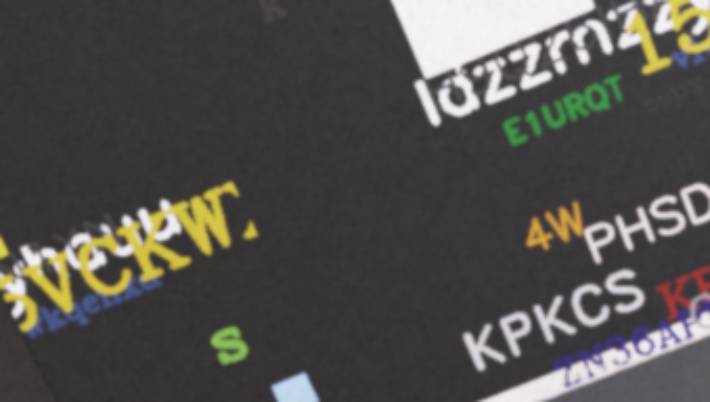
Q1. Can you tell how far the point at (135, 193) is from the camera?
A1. 15cm.

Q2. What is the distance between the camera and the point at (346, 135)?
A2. 14.7cm.

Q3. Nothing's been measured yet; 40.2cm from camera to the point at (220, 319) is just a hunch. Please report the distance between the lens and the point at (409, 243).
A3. 15.1cm.

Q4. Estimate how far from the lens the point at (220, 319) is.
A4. 15.4cm.

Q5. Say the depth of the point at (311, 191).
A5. 14.9cm.

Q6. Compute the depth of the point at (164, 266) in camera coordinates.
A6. 15.2cm.

